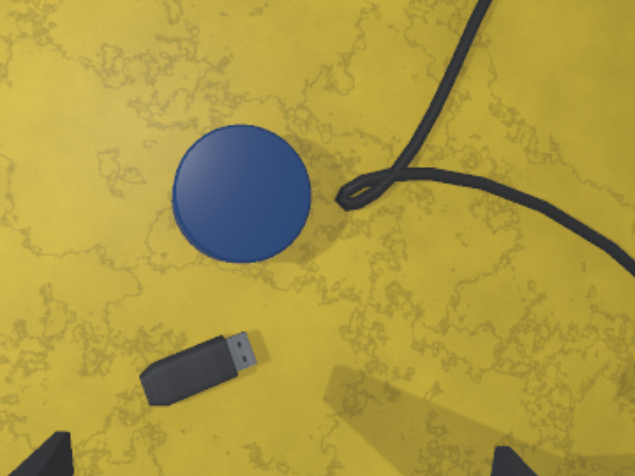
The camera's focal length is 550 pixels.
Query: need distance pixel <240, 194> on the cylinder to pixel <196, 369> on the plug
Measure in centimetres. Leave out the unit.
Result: 7.2
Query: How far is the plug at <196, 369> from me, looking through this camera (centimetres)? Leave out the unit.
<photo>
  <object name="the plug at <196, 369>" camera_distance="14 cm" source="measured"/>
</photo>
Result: 14
